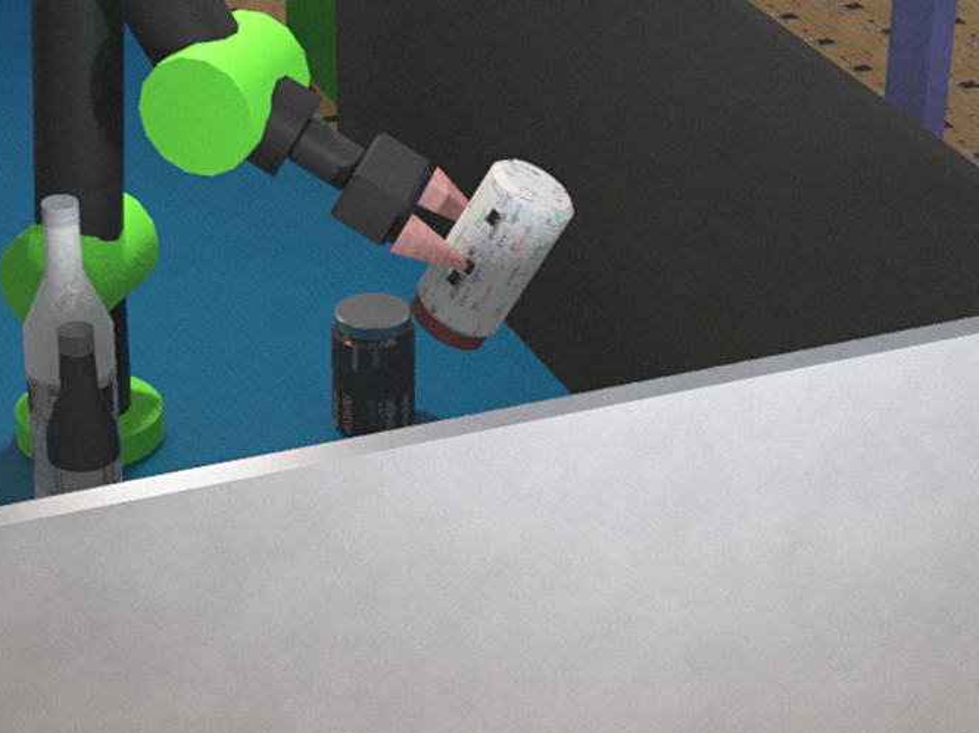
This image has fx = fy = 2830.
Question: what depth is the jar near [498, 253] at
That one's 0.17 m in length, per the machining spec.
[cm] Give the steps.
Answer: Real size = 17.0 cm (your figure)
Edges: (437, 339), (544, 172)
Size in pixels = sqrt((544 - 437)^2 + (339 - 172)^2) = 198 px
Depth = focal length * real size / size in pixels = 2830 * 17.0 / 198 = 243.0 cm
